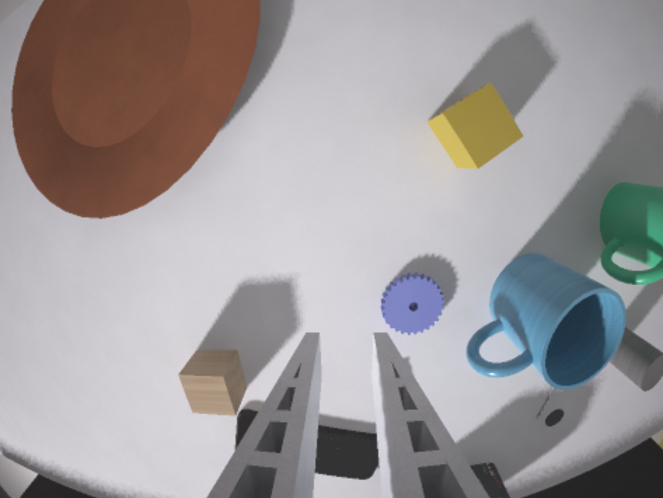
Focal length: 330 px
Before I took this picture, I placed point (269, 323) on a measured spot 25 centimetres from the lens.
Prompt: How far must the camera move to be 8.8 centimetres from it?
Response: 16.2 centimetres

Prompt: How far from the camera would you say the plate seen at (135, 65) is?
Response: 20.1 centimetres

